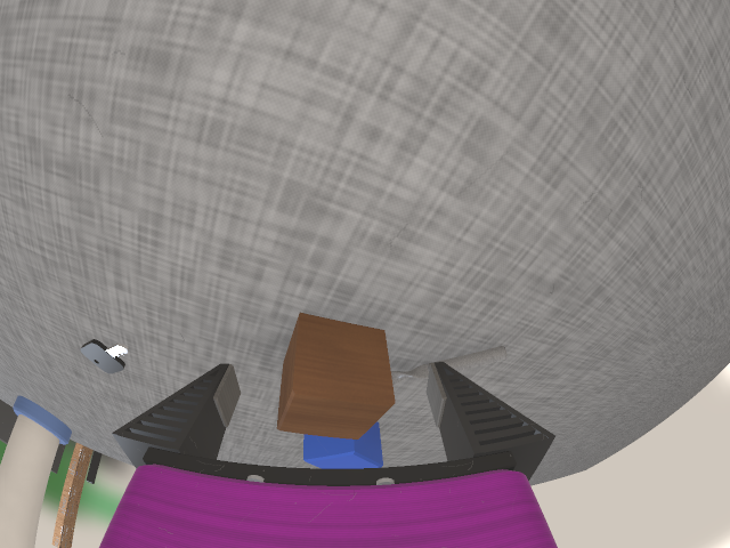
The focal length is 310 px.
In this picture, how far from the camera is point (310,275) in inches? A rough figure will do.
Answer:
Approximately 4 inches
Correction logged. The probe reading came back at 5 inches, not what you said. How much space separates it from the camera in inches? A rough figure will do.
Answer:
5 inches
